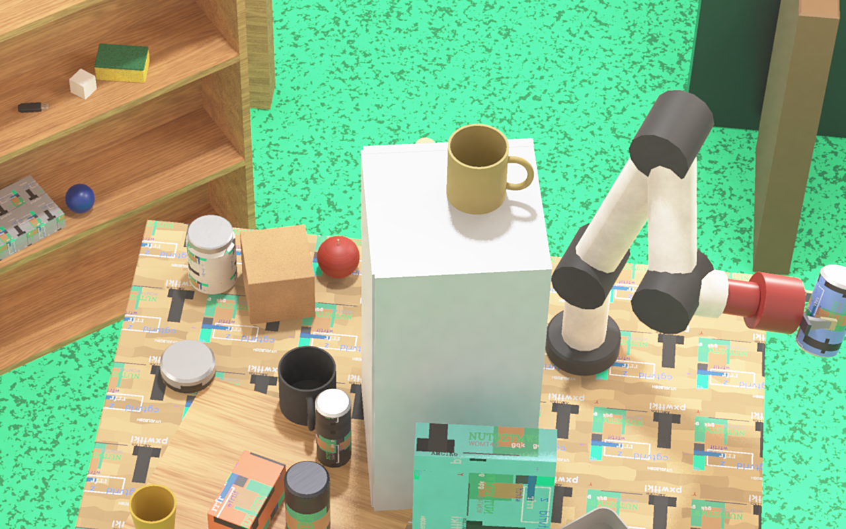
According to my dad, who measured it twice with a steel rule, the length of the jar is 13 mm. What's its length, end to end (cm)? It looks closer to 13 cm, so I'd double-check that 13 mm.
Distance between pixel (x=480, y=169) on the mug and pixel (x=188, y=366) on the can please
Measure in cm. 74 cm.
